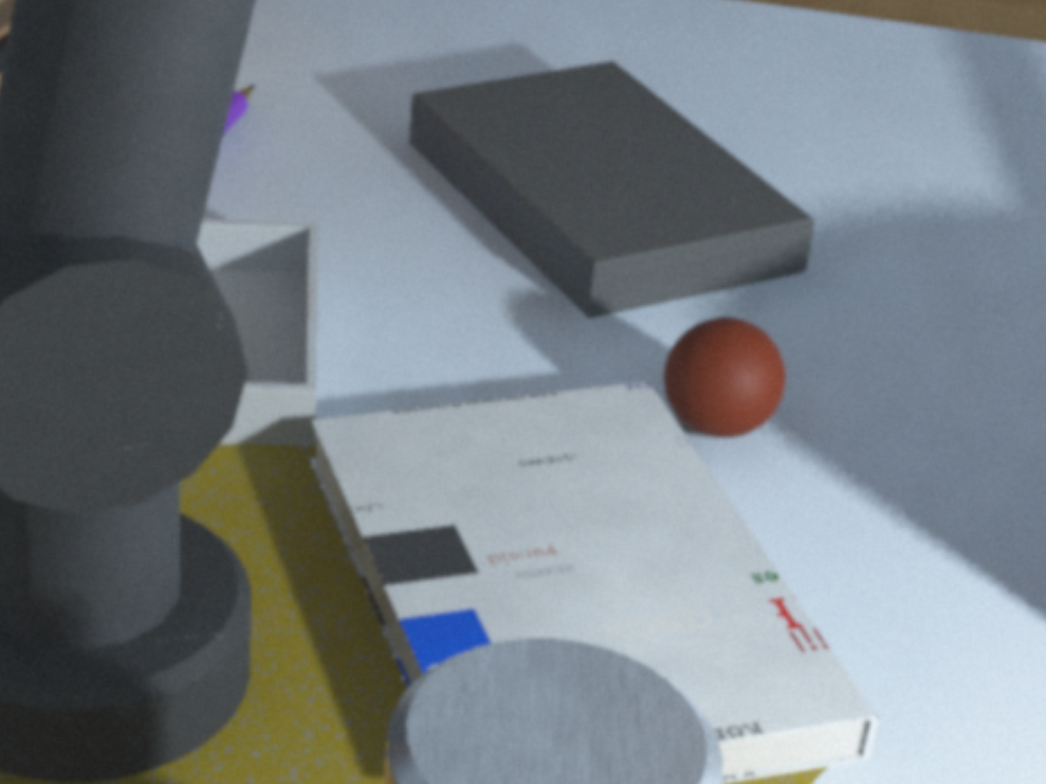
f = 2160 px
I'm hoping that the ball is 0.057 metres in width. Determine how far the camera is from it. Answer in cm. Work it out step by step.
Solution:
Actual span ≈ 4.2 cm
Edges: (663, 377), (784, 377)
Apparent span = 784 − 663 = 121 px
Depth = focal length × actual span / apparent span = 2160 × 4.2 / 121 = 75.0 cm
